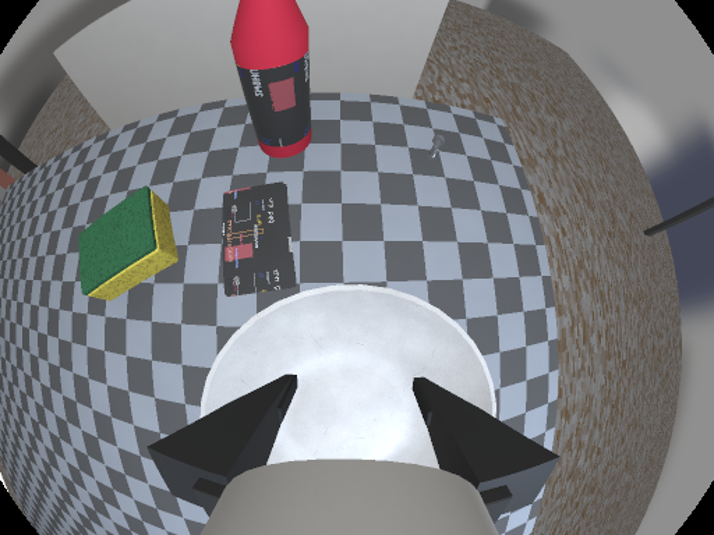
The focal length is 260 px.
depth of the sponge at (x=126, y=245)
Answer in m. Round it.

About 0.13 m.

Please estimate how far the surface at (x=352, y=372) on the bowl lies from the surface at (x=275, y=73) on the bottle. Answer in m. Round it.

About 0.19 m.

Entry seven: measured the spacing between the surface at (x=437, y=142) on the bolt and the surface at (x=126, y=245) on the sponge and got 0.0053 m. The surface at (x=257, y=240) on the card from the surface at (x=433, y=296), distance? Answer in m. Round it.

About 0.14 m.

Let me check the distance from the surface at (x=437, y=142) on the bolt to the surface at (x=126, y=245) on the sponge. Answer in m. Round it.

I think there's been a mix-up: it looks like 0.27 m, not 0.0053 m.

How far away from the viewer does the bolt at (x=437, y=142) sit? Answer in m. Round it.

About 0.21 m.

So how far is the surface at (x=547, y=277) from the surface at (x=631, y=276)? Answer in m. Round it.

About 2.38 m.

